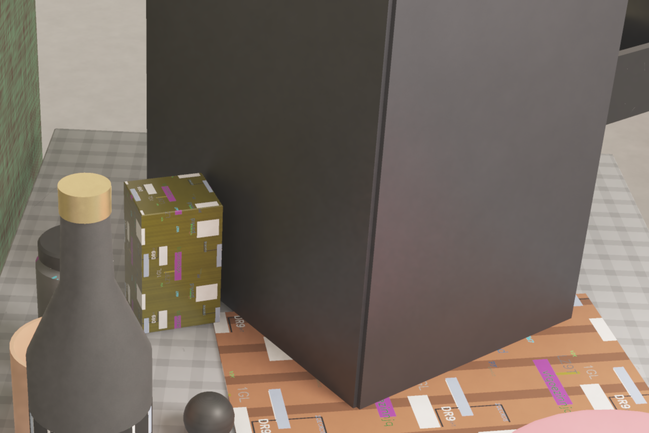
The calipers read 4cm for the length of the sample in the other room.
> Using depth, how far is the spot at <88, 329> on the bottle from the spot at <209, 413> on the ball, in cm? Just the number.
25.6
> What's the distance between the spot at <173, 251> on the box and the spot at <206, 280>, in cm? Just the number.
4.5
